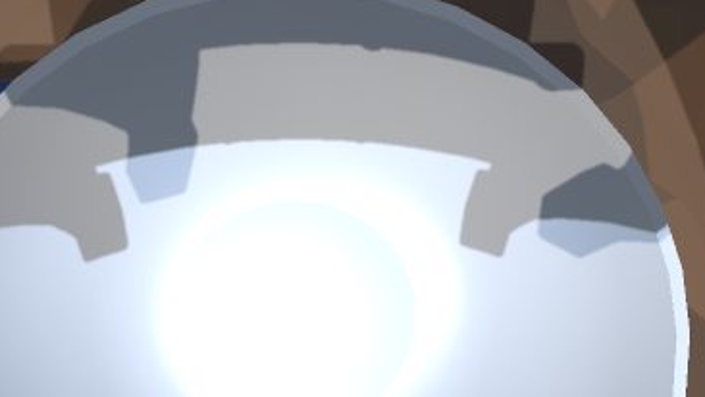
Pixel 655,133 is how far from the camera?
Roughly 18 centimeters
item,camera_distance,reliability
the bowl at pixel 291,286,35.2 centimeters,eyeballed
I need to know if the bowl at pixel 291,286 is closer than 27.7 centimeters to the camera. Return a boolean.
True
